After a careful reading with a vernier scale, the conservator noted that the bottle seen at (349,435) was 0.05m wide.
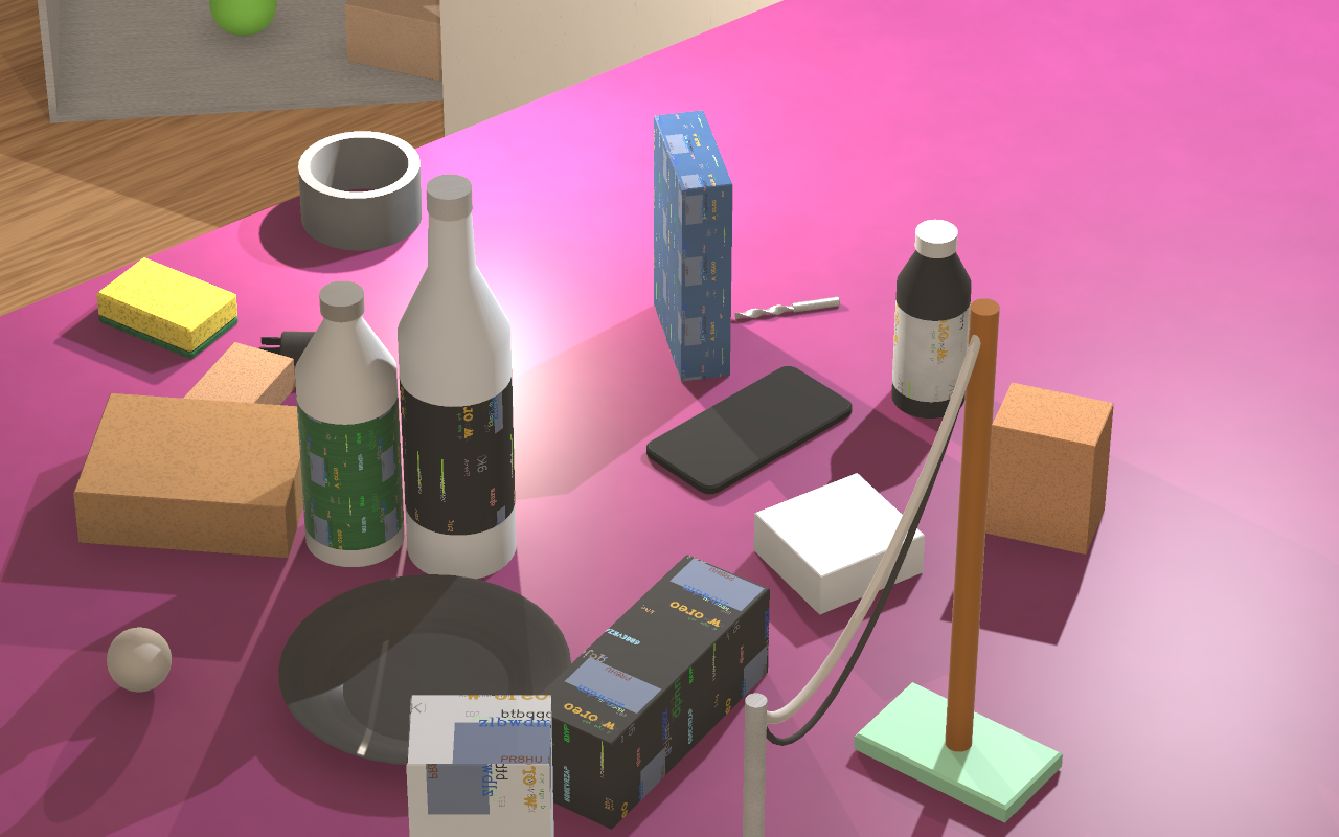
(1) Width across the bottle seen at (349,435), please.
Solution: 0.05m
